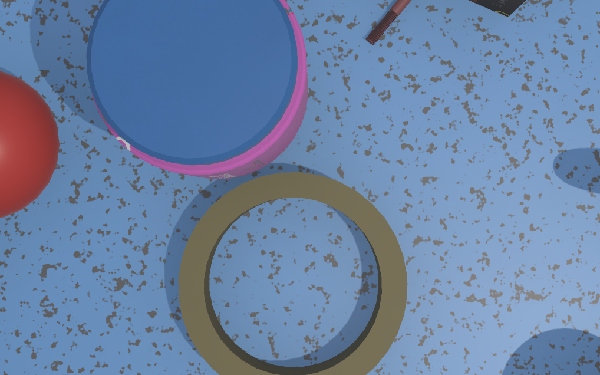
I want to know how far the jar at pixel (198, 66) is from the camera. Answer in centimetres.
36.7 cm

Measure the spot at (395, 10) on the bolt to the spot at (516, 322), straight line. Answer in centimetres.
14.9 cm

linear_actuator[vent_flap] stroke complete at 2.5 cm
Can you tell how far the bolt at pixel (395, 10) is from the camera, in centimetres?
47.3 cm

